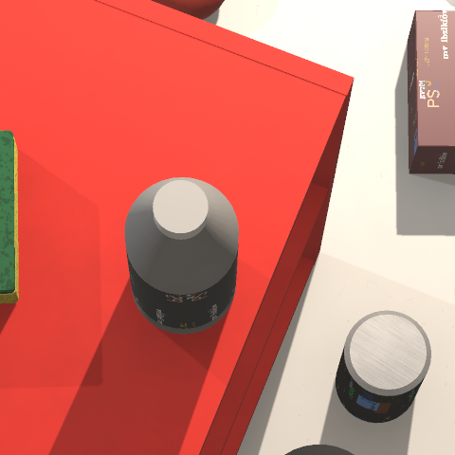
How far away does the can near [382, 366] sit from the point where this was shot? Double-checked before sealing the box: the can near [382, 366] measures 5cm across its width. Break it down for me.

Physical size ≈ 5.0 cm (given)
Opposite edges: (342, 353), (422, 380)
Size in the image = √((422 - 342)² + (380 - 353)²) = 84 px
Focal length ≈ 2160 px
Depth = focal length × physical size / size in the image = 2160 × 5.0 / 84 = 128.6 cm
